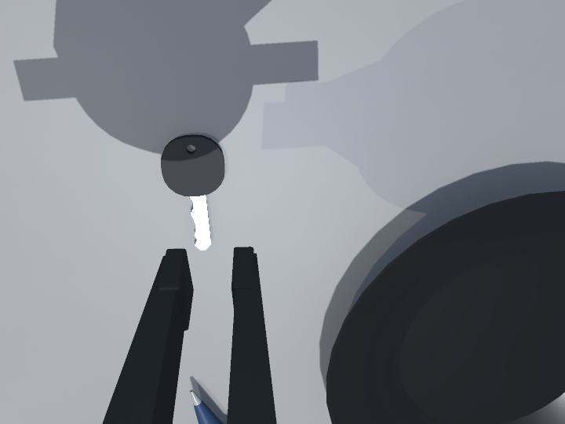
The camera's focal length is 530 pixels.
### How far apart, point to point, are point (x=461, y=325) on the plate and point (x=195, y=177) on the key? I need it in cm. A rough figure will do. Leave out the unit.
16

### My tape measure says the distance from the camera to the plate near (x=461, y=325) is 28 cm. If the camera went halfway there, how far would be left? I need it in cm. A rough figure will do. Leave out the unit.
14

